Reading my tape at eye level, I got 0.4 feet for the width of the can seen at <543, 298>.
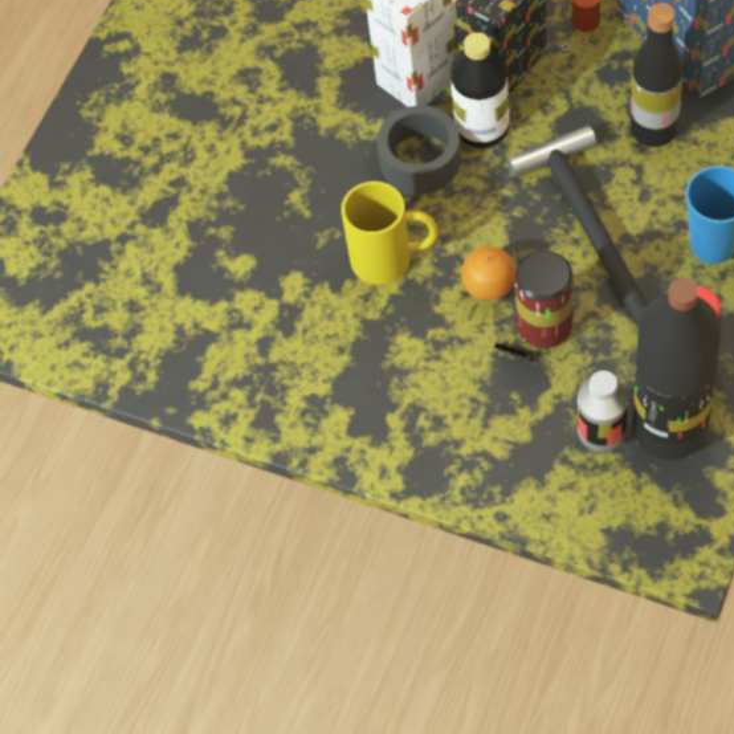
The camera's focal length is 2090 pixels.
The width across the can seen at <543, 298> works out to 0.4 feet.
